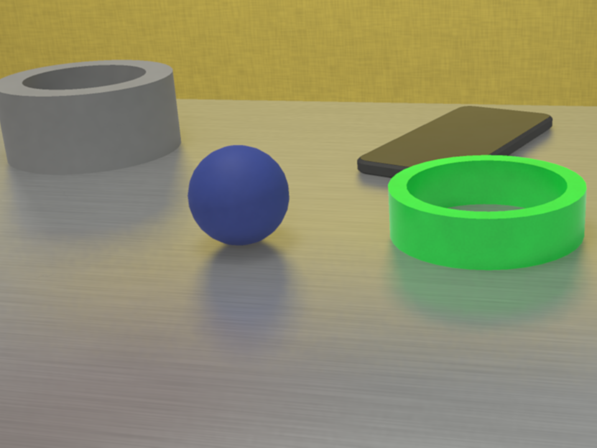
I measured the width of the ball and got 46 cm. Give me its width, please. 46 cm can't be right. It looks like about 46 mm.
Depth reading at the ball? 405 mm
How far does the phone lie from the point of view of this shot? 563 mm
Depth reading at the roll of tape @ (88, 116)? 537 mm
